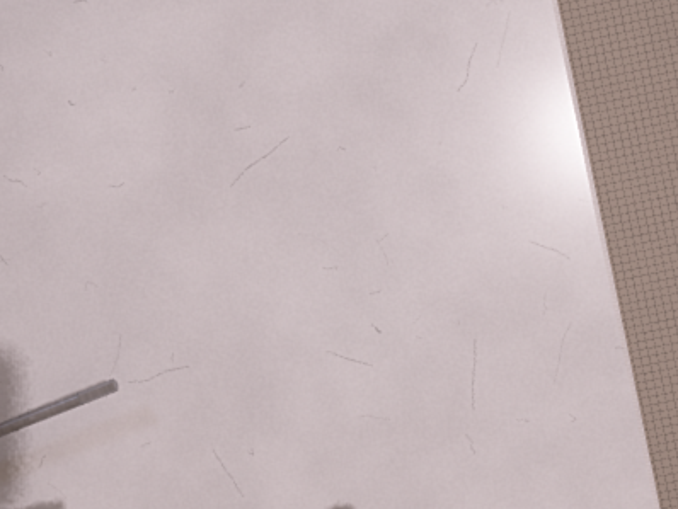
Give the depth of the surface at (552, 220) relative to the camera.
Around 19.9 centimetres.
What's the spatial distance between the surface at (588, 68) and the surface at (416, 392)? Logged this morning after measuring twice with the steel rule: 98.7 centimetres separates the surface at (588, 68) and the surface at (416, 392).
It's 98.7 centimetres.
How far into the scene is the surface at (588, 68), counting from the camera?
107.5 centimetres from the camera.
